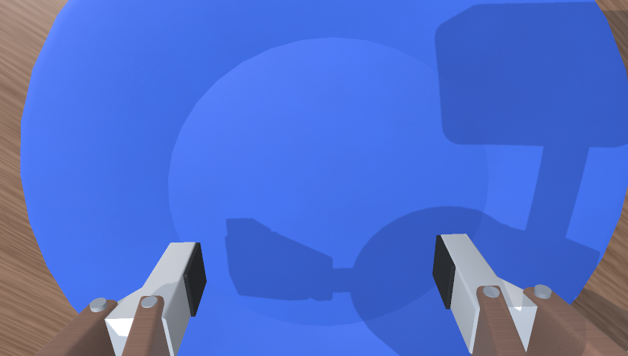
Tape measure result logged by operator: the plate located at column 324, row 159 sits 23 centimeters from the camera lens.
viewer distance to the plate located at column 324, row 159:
23 centimeters.
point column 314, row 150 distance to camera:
22.8 centimeters.
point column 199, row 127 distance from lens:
22 centimeters.
